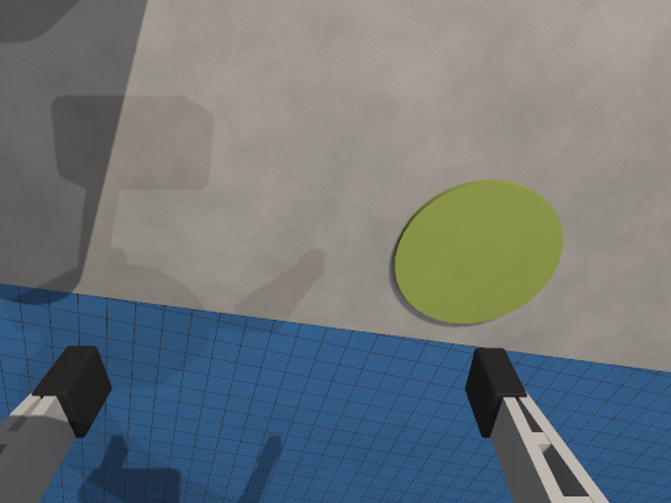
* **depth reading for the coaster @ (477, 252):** 0.23 m
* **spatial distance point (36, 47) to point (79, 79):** 0.02 m
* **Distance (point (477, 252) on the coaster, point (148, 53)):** 0.19 m
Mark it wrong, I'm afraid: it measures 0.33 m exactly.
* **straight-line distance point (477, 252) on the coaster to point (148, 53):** 0.33 m
